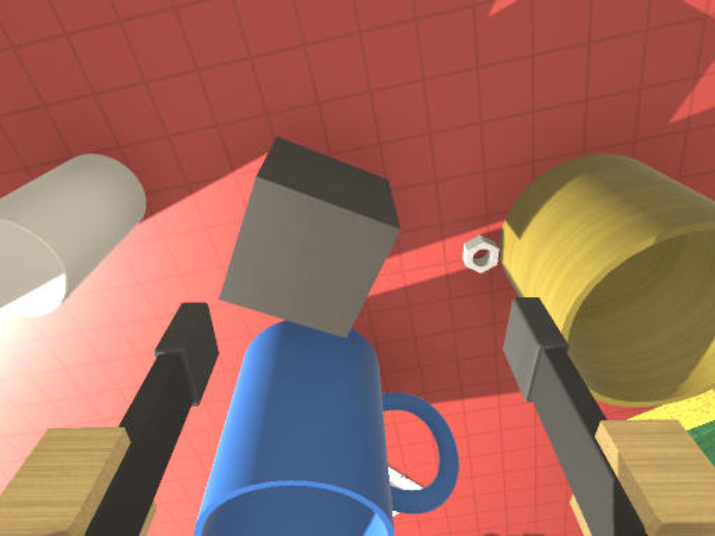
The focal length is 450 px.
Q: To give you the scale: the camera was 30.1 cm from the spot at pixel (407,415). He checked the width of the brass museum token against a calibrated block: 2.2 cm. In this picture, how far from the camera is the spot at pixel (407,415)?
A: 30.1 cm
